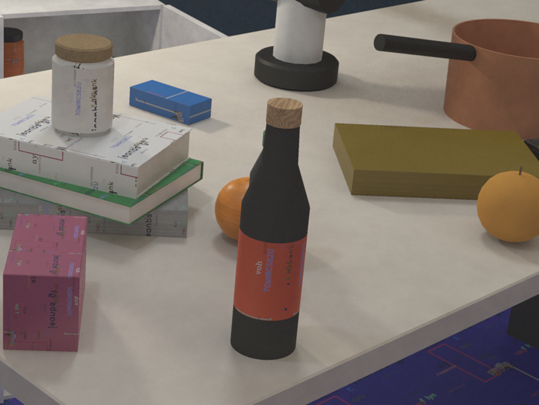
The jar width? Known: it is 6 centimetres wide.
6 centimetres wide.
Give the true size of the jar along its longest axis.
10 centimetres end to end.
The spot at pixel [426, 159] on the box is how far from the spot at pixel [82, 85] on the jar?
41 centimetres
